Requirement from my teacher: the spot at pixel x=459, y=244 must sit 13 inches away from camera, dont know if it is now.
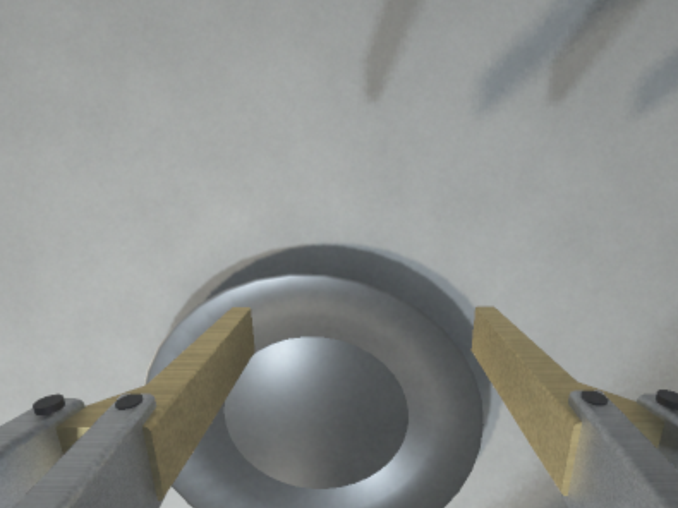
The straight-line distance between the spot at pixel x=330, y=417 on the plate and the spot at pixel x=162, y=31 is 10.7 inches.
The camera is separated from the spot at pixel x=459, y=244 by 9.3 inches.
